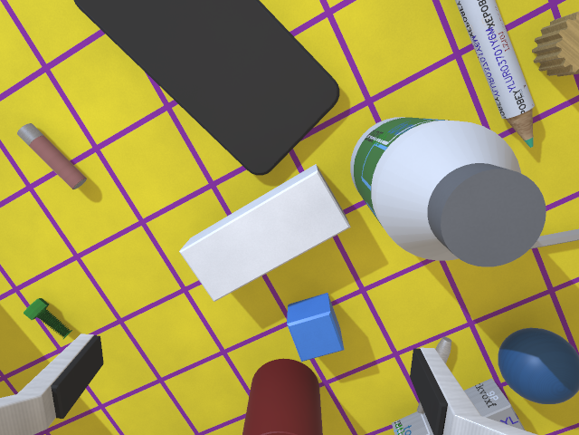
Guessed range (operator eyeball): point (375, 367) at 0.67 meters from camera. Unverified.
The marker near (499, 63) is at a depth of 0.206 meters.
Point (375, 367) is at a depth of 0.272 meters.
